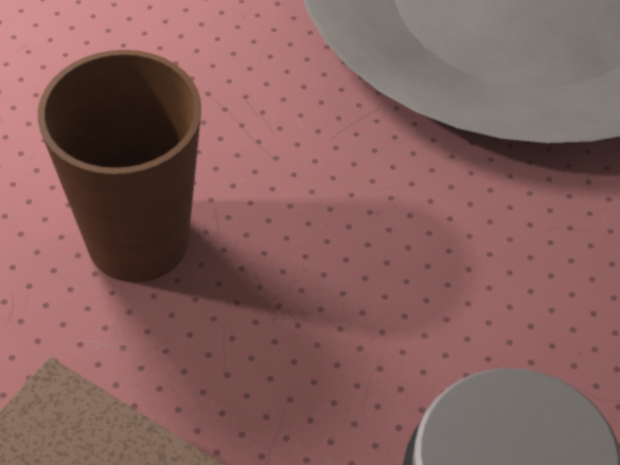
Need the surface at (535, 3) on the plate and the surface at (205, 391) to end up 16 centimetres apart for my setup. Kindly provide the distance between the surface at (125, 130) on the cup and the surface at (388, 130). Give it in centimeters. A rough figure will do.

15 centimetres

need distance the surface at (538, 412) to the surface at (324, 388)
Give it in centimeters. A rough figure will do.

15 centimetres

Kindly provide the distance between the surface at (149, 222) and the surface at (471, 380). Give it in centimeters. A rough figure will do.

18 centimetres

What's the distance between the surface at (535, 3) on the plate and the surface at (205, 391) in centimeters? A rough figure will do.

31 centimetres

